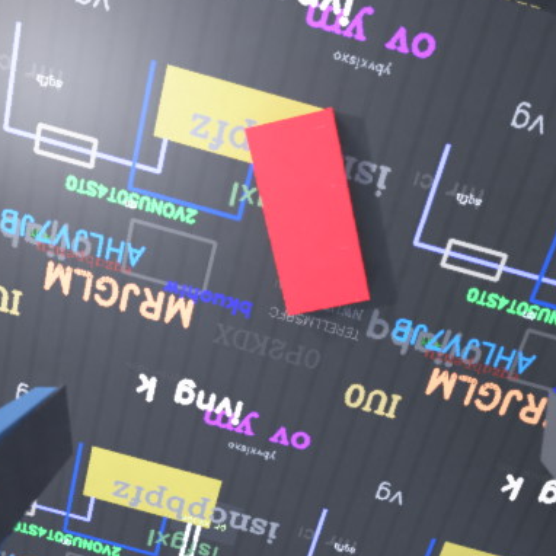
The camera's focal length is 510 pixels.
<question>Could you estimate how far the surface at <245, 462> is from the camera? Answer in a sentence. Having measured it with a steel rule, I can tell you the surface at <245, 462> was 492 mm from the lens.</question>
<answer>You said it's 492 mm.</answer>
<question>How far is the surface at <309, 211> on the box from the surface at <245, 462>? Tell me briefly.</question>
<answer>Straight line: 252 mm.</answer>
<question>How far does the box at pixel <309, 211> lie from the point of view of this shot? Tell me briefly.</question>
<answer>Depth: 400 mm.</answer>
